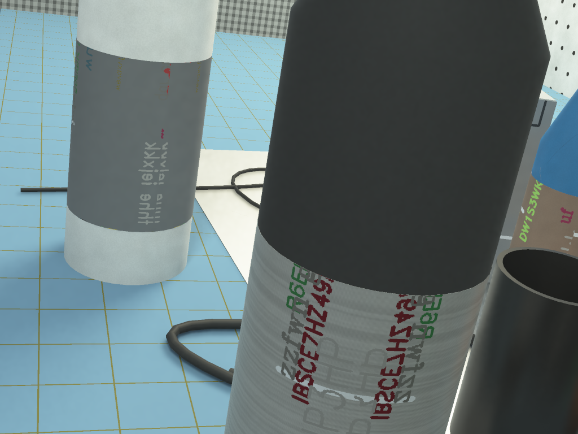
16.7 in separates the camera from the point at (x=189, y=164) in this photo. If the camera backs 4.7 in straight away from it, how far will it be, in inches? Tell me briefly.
Going by the figure you gave, it's 21.4 in.

